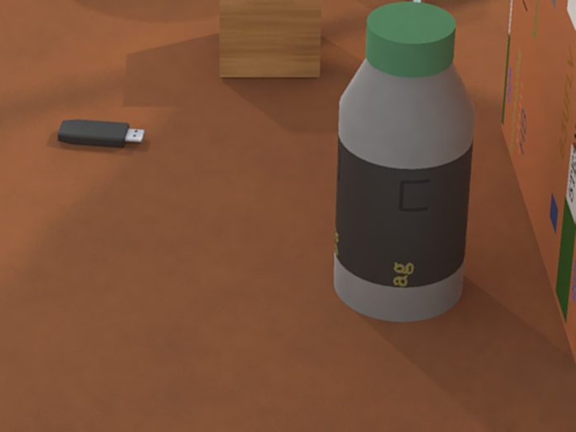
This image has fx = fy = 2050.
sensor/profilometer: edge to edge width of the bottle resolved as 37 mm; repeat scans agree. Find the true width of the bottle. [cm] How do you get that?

Physical size = 3.7 cm (your figure)
No estimate is needed, so the answer is 3.7 cm.
